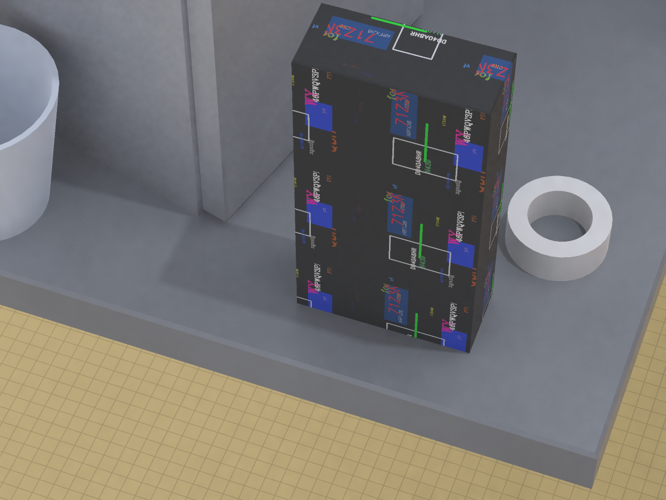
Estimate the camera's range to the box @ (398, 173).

0.892 m

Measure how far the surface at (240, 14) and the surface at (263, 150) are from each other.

0.107 m

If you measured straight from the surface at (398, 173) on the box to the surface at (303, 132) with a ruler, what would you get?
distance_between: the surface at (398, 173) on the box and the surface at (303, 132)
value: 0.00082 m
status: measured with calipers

I think there's been a mix-up: it looks like 0.045 m, not 0.00082 m.

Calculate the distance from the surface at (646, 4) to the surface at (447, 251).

0.267 m

